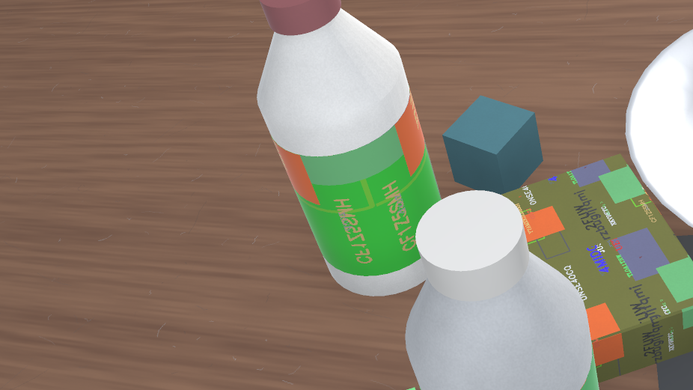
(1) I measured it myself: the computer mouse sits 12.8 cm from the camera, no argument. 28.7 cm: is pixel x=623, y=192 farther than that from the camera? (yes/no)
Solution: yes
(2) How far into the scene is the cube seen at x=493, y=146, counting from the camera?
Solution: 44.9 cm
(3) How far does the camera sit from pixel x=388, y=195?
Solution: 40.4 cm
